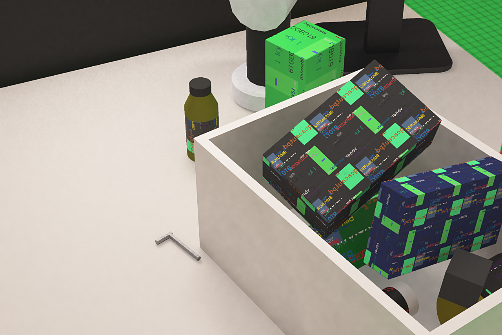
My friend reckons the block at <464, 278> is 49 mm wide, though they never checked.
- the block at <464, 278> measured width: 39 mm
